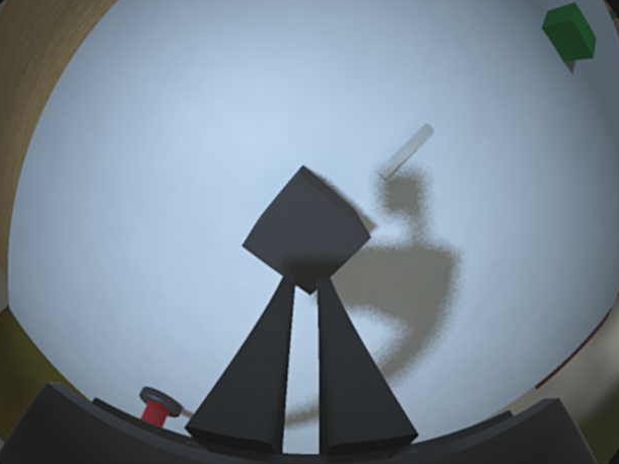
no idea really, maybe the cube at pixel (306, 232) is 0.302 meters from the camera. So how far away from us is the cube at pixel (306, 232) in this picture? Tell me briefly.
Roughly 0.127 meters.
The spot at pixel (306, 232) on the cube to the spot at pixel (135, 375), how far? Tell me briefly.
Estimated: 0.437 meters.
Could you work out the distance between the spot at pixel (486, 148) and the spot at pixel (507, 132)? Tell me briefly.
It's about 0.033 meters.
